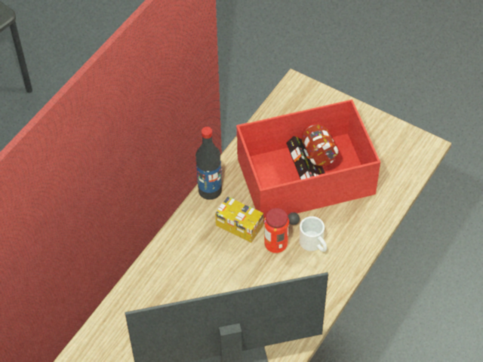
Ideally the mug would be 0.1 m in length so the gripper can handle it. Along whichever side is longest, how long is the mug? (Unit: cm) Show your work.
Distance ≈ 336.3 cm
Opposite edges: (313, 216), (313, 250)
Size in the image = 250 - 216 = 34 px
Focal length ≈ 1110 px
Actual size = distance × size in the image / focal length = 336.3 × 34 / 1110 = 10.3 cm
